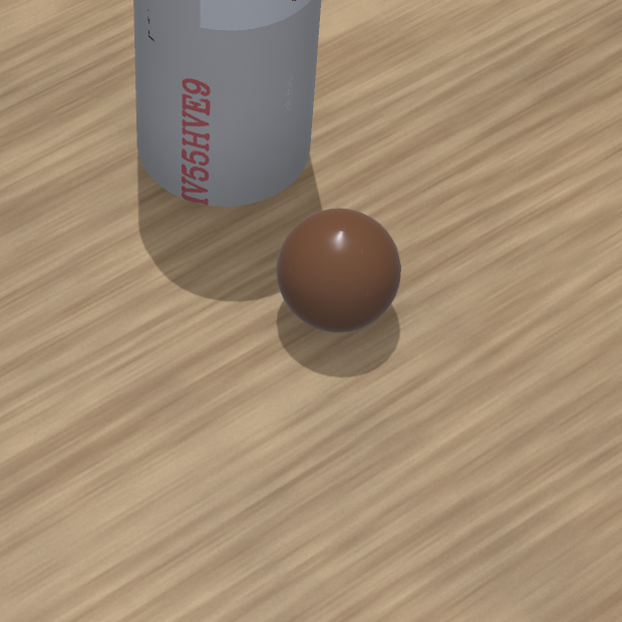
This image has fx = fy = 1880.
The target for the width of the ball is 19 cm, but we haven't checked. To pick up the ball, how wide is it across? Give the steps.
Distance from the camera ≈ 59.3 cm
Opposite edges: (290, 308), (386, 231)
Size in pixels = sqrt((386 - 290)^2 + (308 - 231)^2) = 123 px
Actual size = distance from the camera * size in pixels / focal length = 59.3 * 123 / 1880 = 3.9 cm
